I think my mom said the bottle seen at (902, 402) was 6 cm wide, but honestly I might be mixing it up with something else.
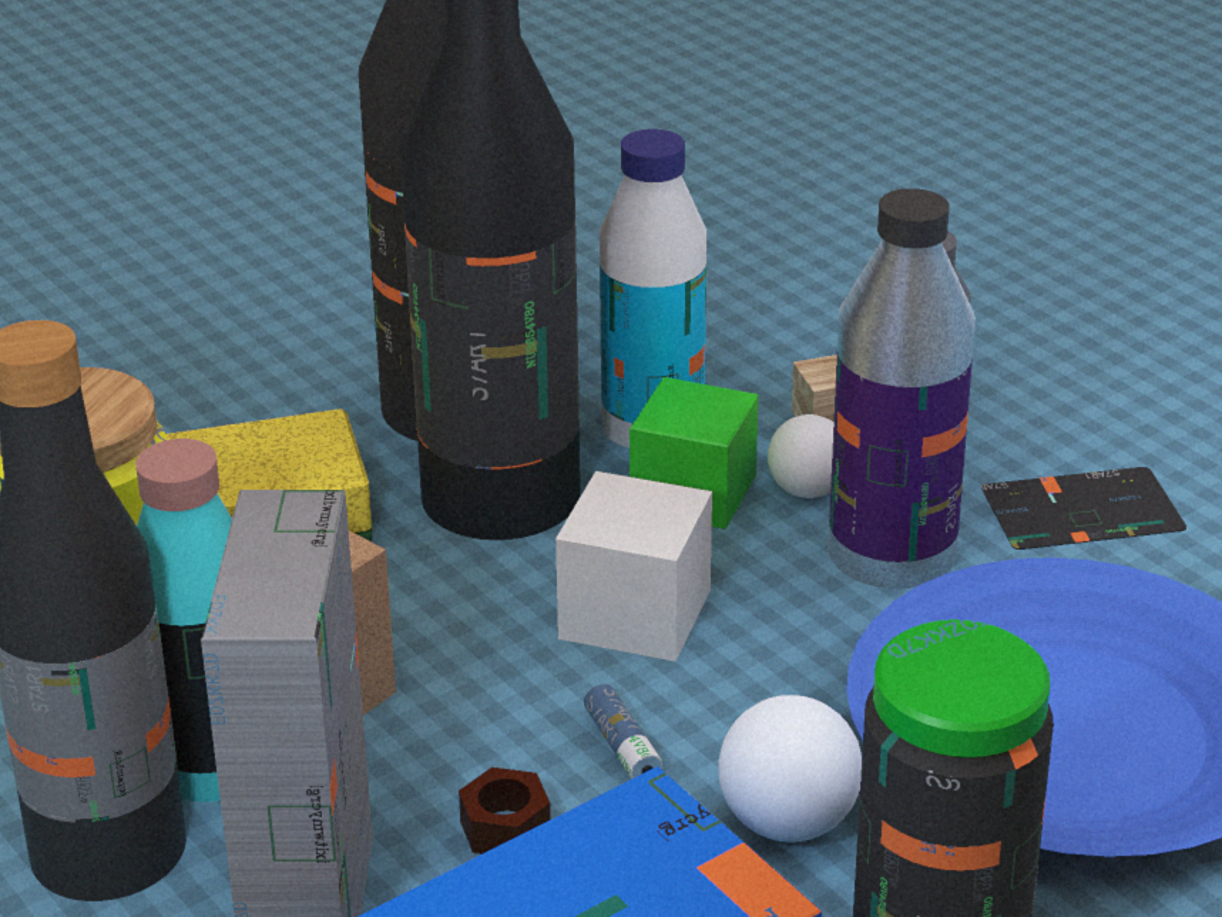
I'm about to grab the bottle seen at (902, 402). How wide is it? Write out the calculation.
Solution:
Depth ~ 106.8 cm
Endpoints: (836, 384), (969, 392)
Apparent size = sqrt((969 - 836)**2 + (392 - 384)**2) = 133 px
Focal length ~ 2440 px
Physical size = depth * apparent size / focal length = 106.8 * 133 / 2440 = 5.8 cm
